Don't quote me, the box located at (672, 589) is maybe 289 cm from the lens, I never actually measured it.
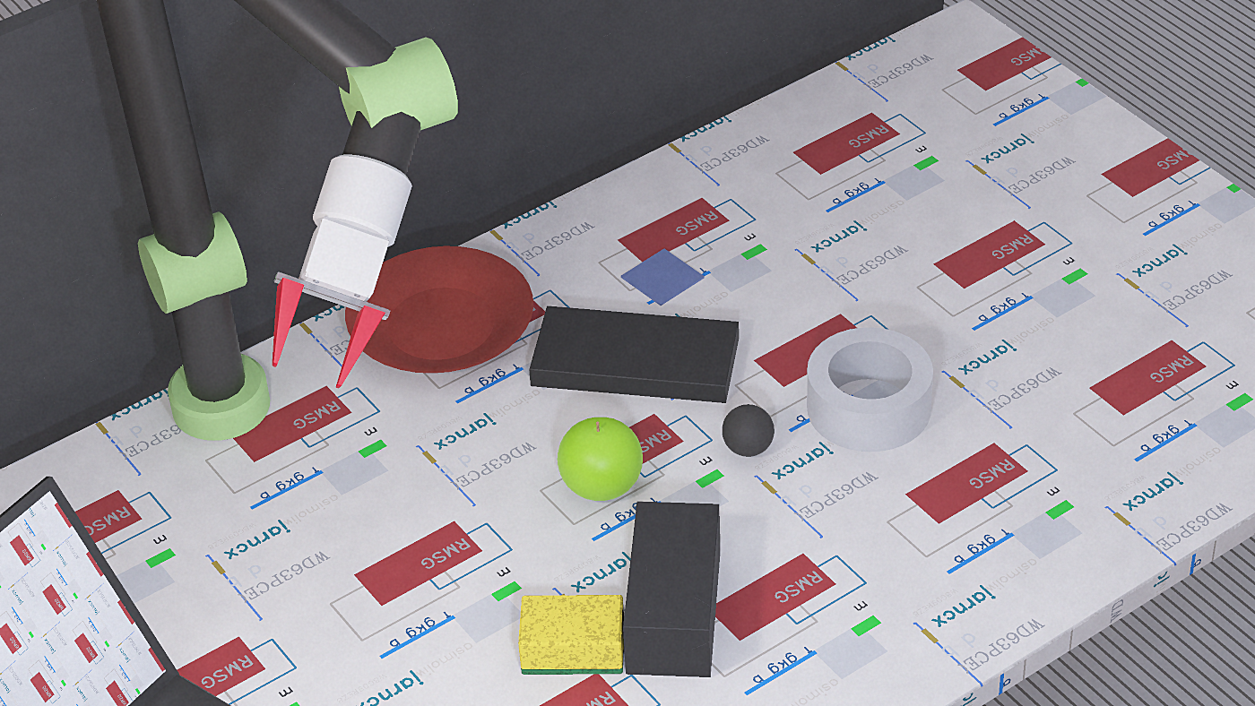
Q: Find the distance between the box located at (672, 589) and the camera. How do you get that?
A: Real size ≈ 15.4 cm
Opposite edges: (665, 675), (678, 503)
Size in the image = √((678 − 665)² + (675 − 503)²) = 172 px
Focal length ≈ 2690 px
Distance = focal length × real size / size in the image = 2690 × 15.4 / 172 = 240.8 cm
